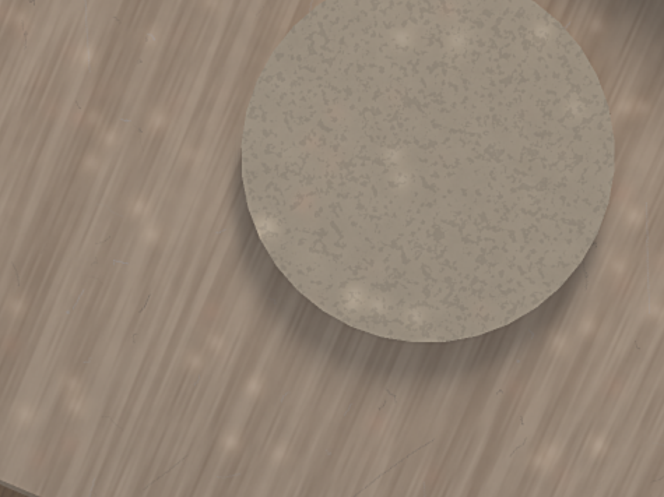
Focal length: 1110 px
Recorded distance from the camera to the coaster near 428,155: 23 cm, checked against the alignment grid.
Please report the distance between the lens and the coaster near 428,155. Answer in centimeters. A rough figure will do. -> 23 cm
